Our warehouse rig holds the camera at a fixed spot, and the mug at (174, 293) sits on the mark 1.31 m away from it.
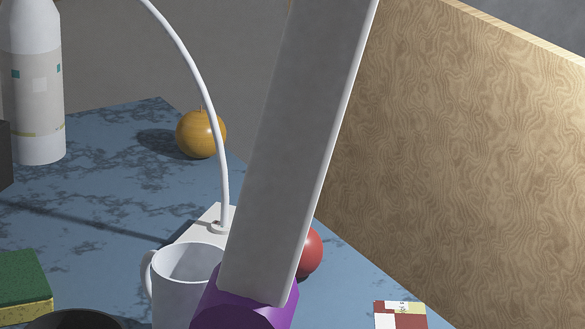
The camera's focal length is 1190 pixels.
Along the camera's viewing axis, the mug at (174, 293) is 1.31 m out.
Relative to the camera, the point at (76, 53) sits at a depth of 4.968 m.
